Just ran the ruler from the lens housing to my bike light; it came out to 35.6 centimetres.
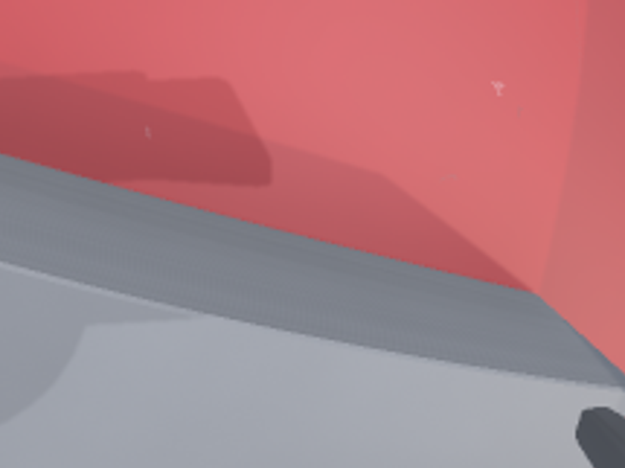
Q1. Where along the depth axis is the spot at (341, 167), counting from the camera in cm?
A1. 18.9 centimetres

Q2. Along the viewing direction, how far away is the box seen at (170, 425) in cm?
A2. 13.7 centimetres

